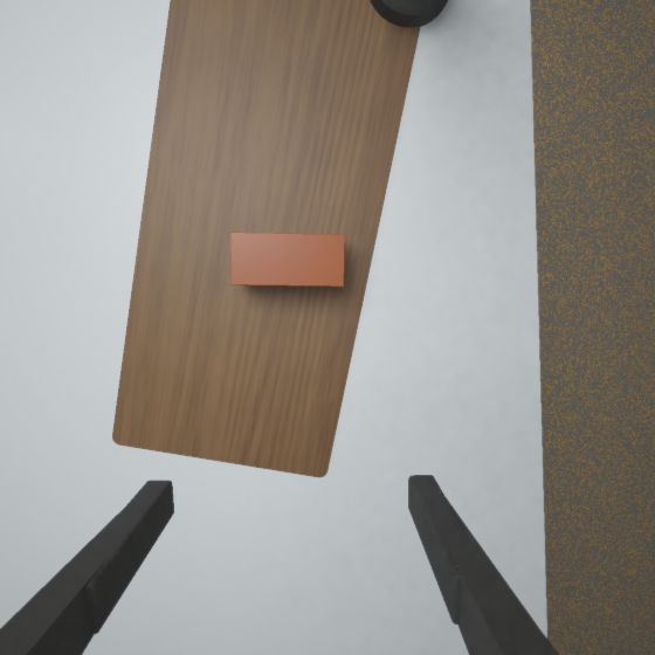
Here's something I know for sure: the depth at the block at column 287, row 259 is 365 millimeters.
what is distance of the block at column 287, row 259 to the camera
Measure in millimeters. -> 365mm
